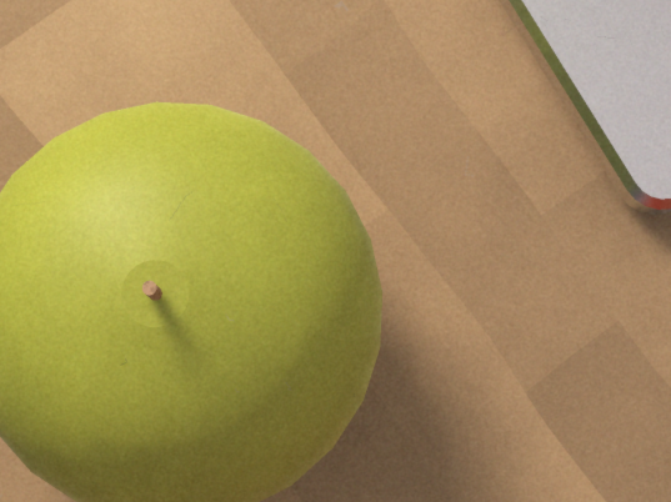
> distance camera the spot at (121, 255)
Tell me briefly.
Maybe 11.7 in.
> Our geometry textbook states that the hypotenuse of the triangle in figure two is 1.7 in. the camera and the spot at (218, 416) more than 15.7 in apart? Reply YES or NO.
NO.
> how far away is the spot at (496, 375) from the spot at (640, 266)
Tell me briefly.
Approximately 1.6 in.
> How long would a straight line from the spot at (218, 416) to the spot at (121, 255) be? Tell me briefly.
About 1.3 in.
